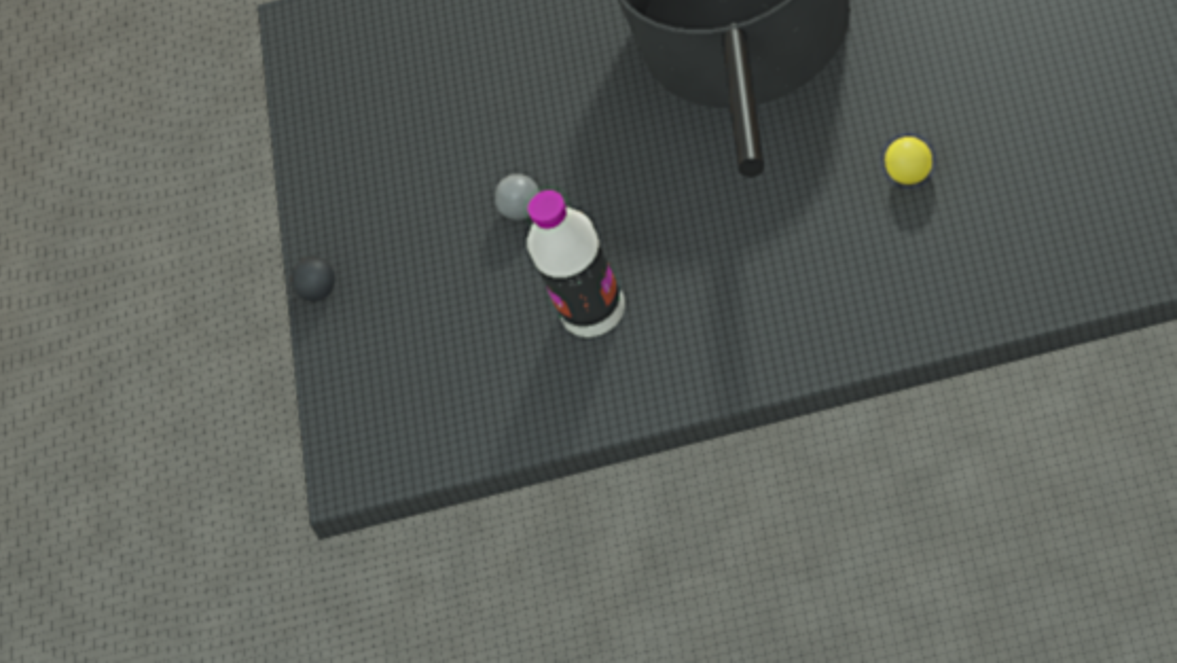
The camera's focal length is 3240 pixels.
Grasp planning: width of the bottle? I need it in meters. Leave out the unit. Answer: 0.05
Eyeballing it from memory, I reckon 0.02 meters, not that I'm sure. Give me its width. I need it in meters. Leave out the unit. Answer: 0.05
